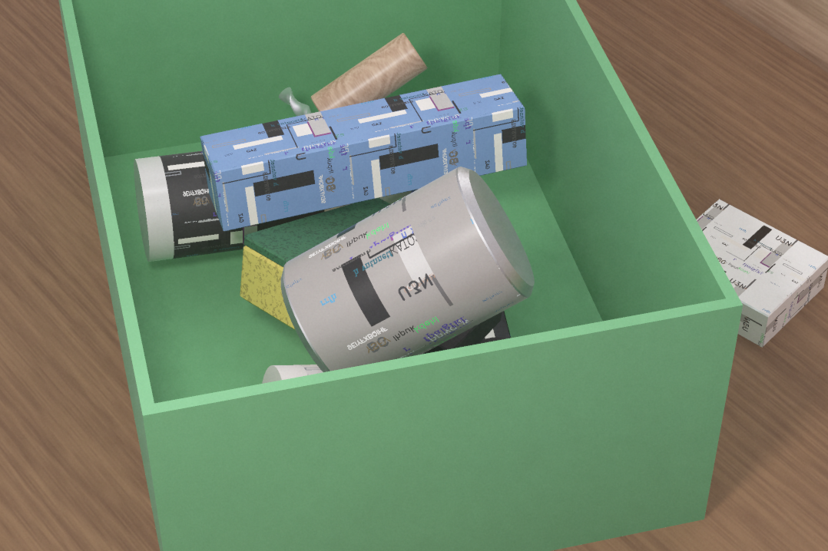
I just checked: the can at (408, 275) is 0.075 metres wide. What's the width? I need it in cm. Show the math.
Real size = 7.5 cm (from the question)
There's nothing to calculate: the width is 7.5 cm.
